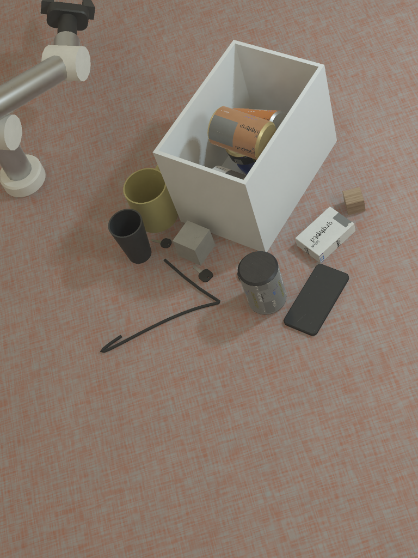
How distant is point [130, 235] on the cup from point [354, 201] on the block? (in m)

Estimated: 0.43 meters.

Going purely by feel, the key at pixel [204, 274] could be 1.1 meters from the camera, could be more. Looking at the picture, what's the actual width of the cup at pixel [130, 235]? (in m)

0.06 meters, roughly.

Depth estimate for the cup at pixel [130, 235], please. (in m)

Depth: 1.89 meters.

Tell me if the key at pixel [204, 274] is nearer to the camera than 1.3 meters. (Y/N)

N

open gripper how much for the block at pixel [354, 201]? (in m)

About 0.04 meters.

